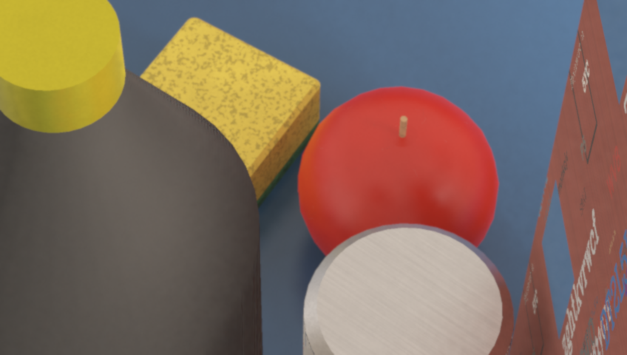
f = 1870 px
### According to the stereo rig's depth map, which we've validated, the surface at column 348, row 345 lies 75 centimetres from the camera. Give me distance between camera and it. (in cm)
75 centimetres.

